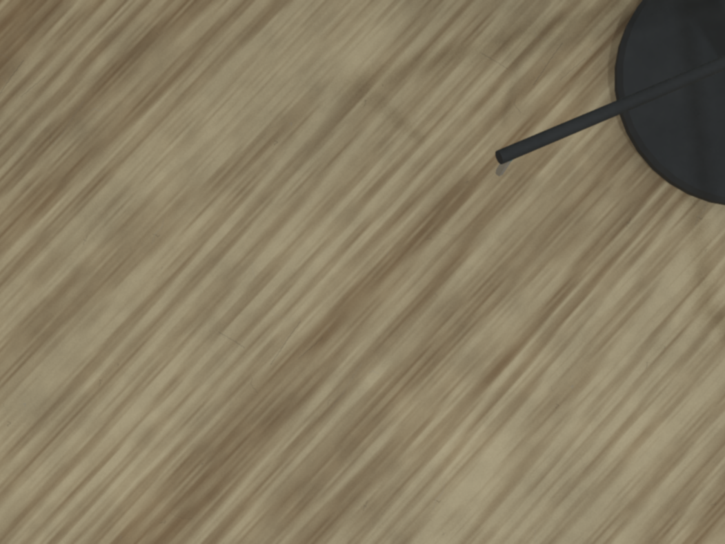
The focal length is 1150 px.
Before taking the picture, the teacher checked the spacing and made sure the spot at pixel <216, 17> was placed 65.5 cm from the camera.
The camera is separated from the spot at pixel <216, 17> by 65.5 cm.
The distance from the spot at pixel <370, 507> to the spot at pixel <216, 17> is 28.9 cm.
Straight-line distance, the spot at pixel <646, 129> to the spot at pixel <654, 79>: 2.9 cm.
